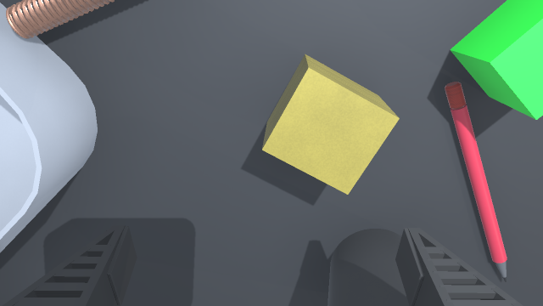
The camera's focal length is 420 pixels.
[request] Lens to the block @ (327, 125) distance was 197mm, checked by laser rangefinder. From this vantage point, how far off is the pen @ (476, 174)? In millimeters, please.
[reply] Approximately 246mm.
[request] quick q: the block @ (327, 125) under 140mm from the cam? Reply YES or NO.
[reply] NO.
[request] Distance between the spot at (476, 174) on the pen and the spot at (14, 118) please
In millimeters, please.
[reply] Approximately 277mm.
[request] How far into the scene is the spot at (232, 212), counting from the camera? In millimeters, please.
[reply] Approximately 271mm.
